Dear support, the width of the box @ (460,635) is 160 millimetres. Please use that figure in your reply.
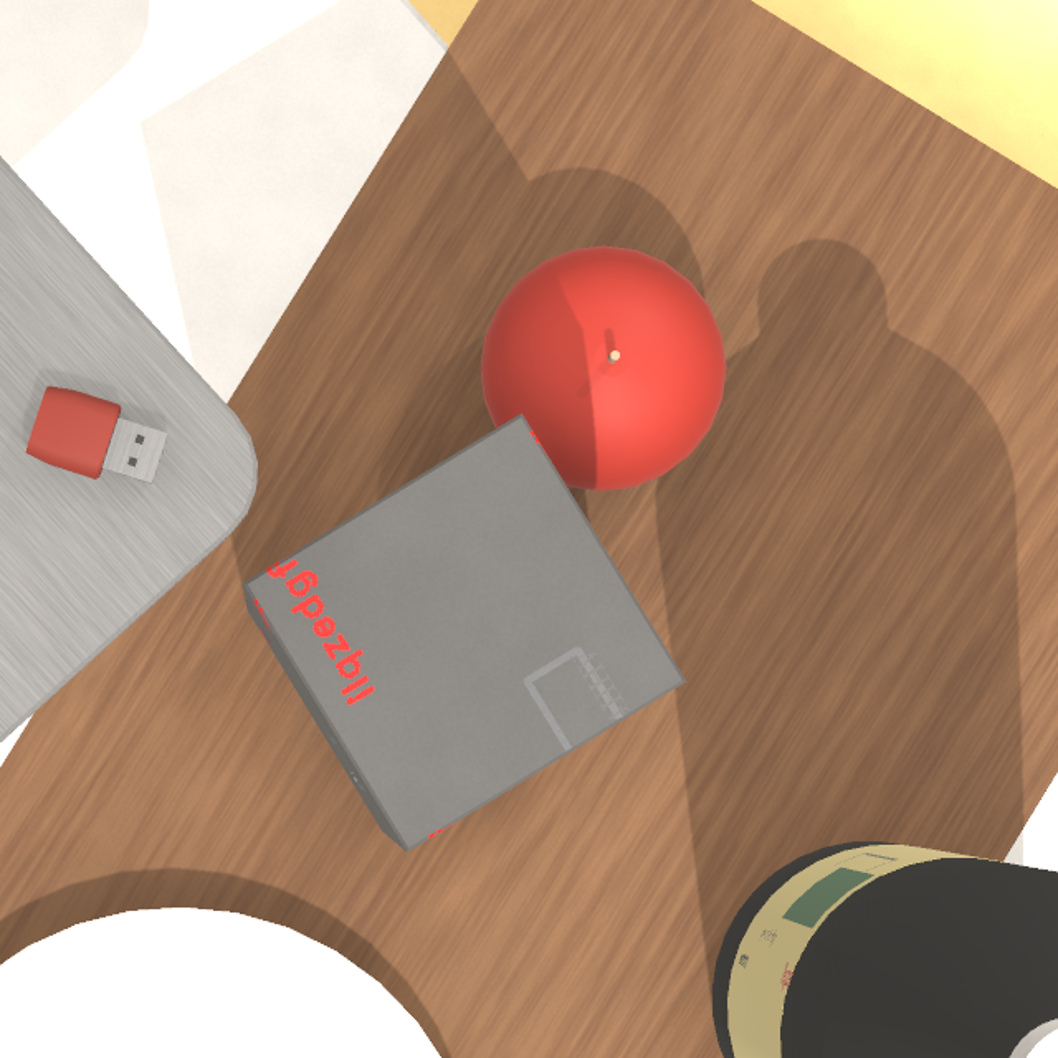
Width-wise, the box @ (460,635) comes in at 160 millimetres.
